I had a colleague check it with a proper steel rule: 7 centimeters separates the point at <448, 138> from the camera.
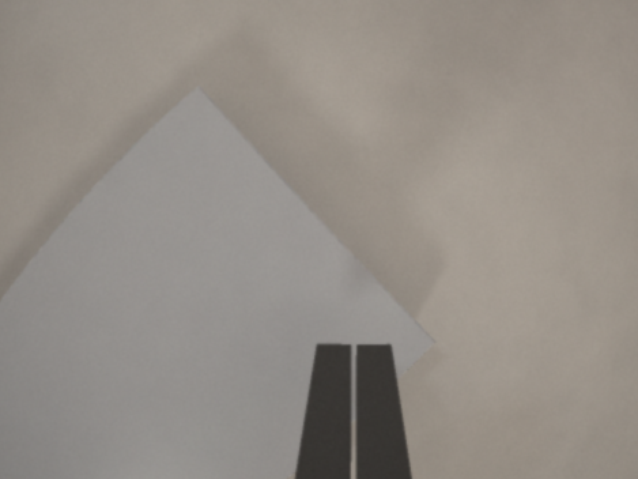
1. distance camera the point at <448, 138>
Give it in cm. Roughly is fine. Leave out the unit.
7
